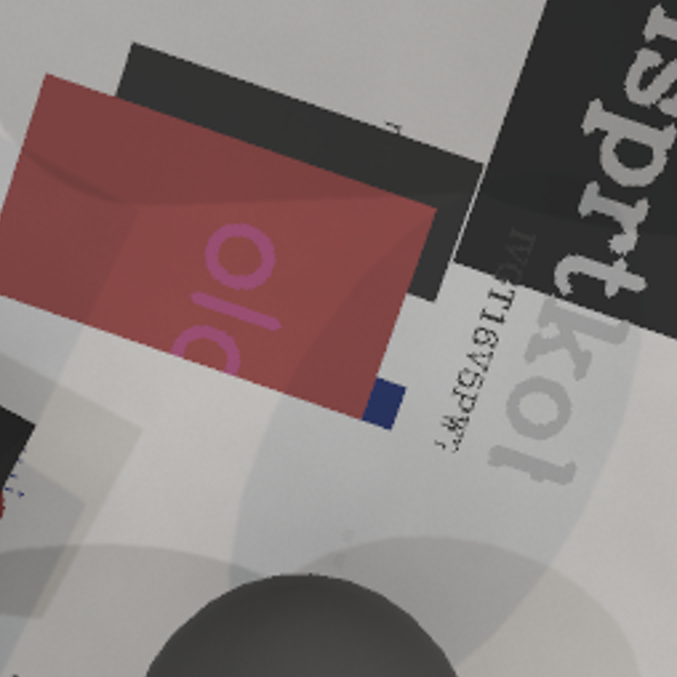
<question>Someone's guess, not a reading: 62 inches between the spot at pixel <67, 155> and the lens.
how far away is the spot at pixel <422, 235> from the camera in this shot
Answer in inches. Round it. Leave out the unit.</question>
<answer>9</answer>
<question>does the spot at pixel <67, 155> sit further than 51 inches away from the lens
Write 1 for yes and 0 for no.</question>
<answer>0</answer>
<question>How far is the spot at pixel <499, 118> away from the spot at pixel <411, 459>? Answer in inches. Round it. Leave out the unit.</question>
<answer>3</answer>
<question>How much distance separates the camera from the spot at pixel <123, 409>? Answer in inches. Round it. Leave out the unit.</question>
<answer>10</answer>
